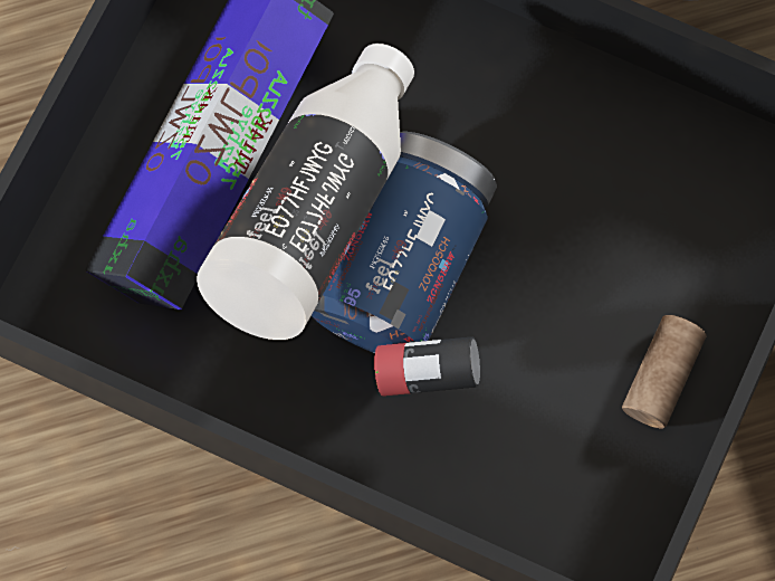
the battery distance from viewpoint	1.29 m.
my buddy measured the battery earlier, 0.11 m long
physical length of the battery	0.11 m.
